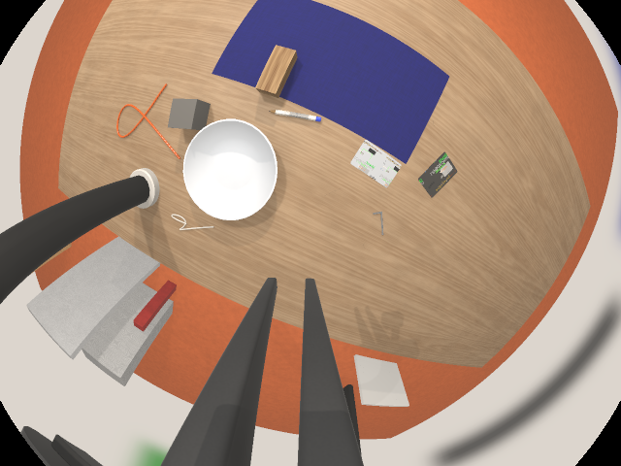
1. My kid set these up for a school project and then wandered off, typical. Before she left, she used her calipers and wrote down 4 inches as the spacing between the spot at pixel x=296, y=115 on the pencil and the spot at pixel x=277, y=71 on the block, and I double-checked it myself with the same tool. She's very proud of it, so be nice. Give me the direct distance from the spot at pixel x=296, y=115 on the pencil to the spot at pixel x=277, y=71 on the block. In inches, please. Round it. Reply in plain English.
It comes to 4 inches.
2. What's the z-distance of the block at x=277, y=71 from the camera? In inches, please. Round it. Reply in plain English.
That's 13 inches.
